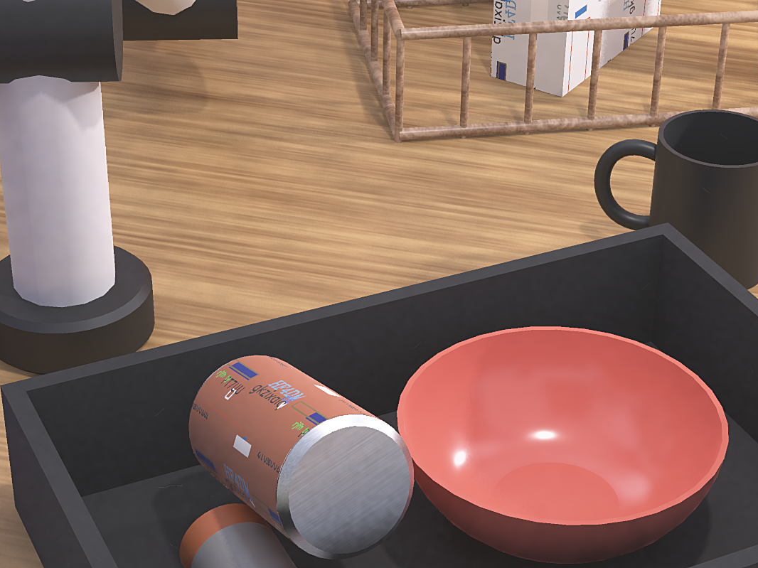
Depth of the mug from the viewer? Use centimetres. 105.7 centimetres
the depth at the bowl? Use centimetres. 95 centimetres
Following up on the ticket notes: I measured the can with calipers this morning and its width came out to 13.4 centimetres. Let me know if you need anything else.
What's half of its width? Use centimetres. 6.7 centimetres
